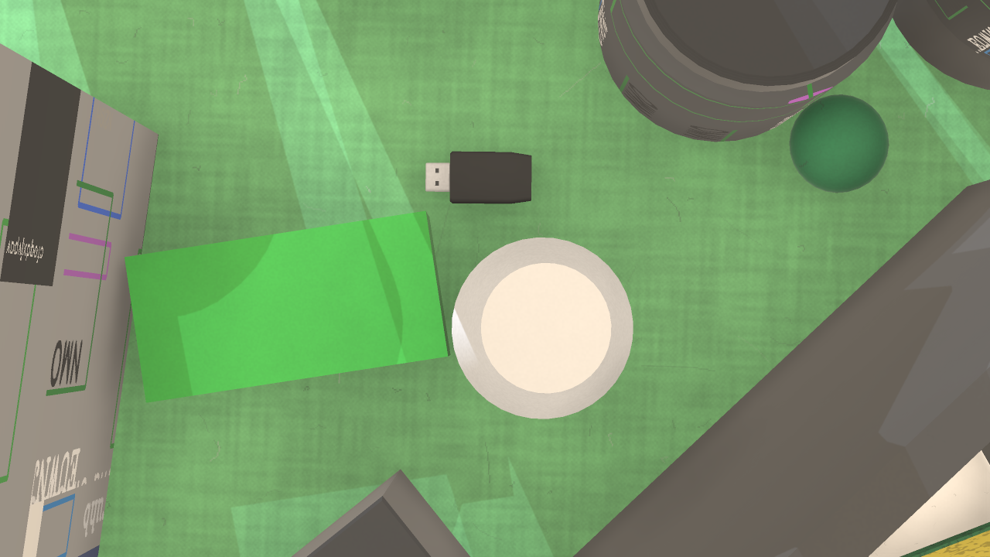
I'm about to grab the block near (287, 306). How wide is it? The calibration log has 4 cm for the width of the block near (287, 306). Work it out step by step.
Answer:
True size ≈ 4.0 cm (as stated)
So the width is 4.0 cm.
